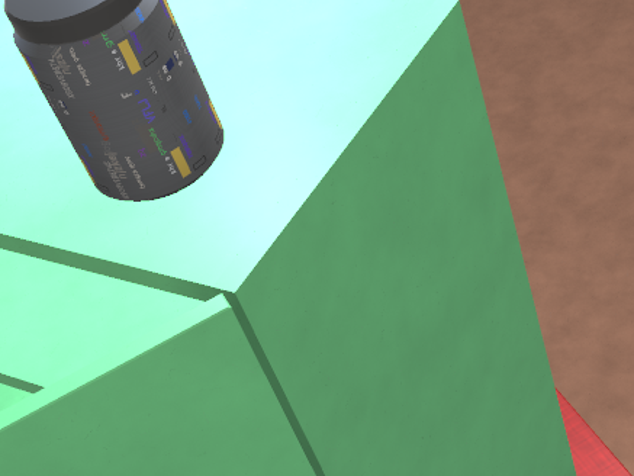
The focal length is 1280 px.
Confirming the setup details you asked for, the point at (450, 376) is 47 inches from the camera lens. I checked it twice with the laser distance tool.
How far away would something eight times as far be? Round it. Going by the figure you gave, it's 376 inches.
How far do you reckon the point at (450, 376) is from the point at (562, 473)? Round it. A string stretched from the point at (450, 376) to the point at (562, 473) would measure 14 inches.
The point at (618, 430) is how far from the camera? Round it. In camera coordinates, the point at (618, 430) has a depth of 99 inches.
